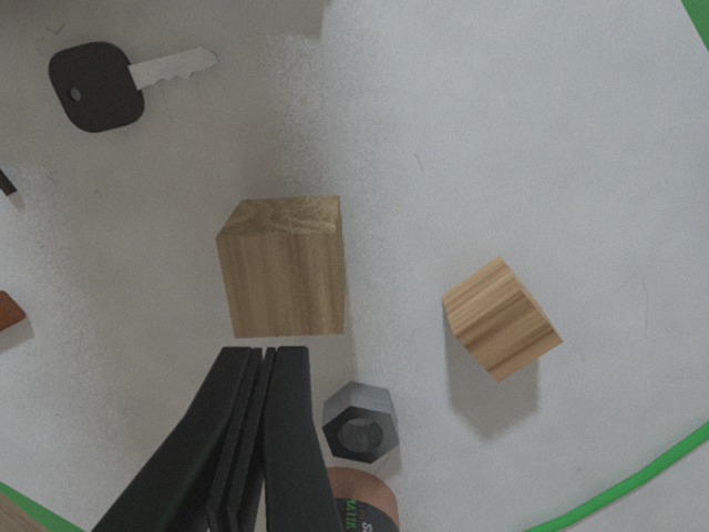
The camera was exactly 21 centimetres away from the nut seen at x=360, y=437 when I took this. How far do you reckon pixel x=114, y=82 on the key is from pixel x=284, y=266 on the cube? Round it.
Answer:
8 centimetres.
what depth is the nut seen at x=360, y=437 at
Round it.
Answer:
21 centimetres.
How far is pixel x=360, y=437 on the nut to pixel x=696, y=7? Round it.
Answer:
19 centimetres.
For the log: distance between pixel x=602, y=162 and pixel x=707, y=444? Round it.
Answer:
15 centimetres.
